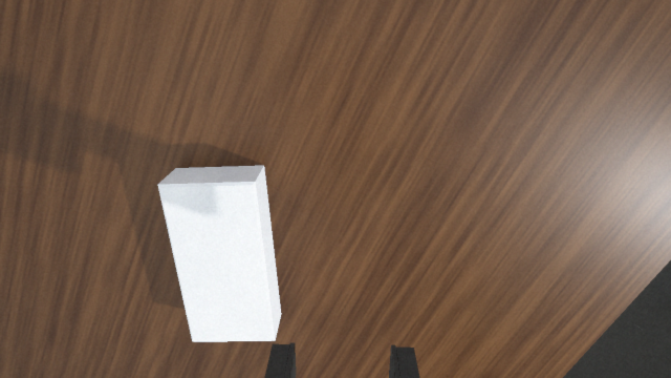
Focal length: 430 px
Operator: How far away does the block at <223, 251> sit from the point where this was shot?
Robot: 20.5 cm.
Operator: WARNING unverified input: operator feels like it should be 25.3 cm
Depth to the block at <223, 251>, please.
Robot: 20.5 cm.
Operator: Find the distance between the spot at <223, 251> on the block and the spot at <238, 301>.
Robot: 3 cm.
